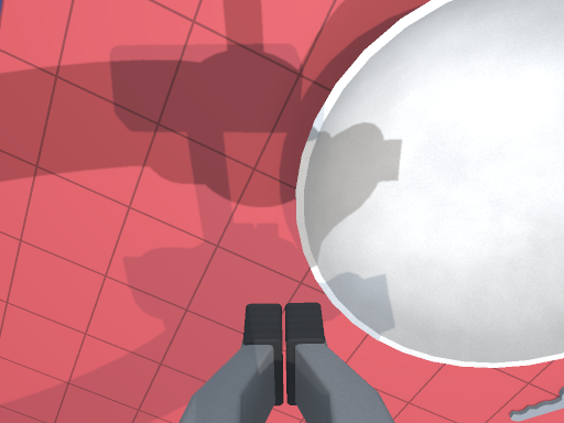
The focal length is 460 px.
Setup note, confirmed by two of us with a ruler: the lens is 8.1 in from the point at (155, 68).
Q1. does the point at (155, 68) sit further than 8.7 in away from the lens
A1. No.

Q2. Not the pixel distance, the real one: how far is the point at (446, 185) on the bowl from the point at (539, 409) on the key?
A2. Roughly 6.5 in.

